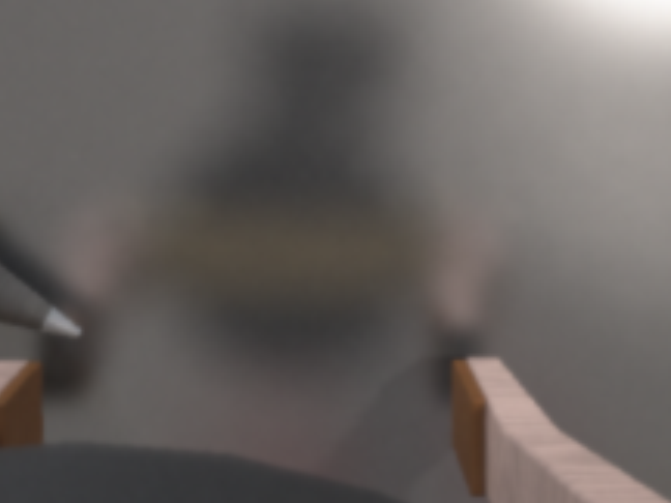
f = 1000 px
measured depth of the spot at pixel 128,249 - 6.5 inches
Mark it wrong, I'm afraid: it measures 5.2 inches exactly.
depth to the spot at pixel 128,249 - 5.2 inches
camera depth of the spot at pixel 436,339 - 5.3 inches
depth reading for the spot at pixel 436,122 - 5.1 inches
